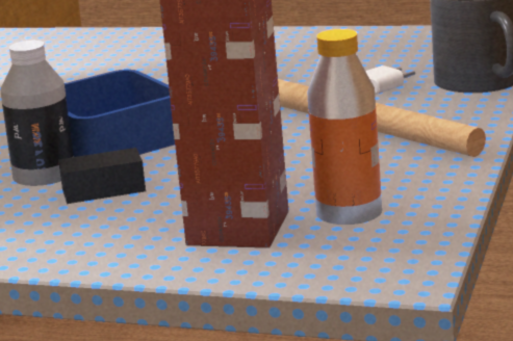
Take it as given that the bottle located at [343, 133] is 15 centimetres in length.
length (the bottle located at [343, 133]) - 15 centimetres.
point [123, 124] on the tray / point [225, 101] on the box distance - 24.7 centimetres.
